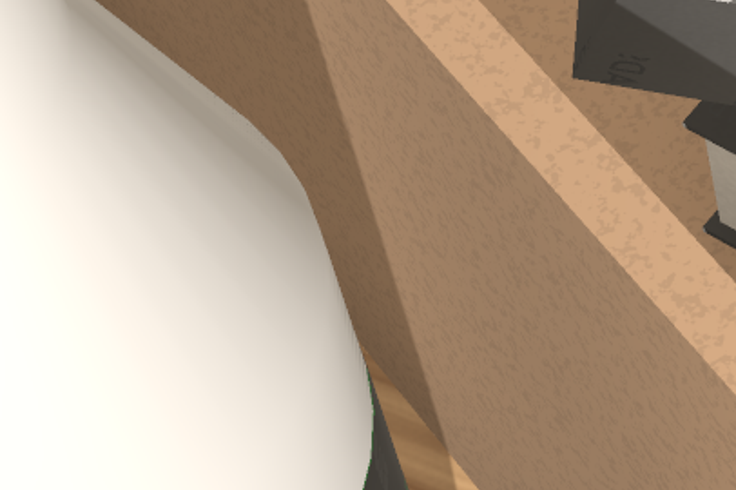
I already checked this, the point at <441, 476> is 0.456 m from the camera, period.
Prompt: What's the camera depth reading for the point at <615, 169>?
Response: 0.339 m

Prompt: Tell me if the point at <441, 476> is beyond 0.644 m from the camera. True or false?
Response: false

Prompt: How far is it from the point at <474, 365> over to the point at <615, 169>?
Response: 0.079 m

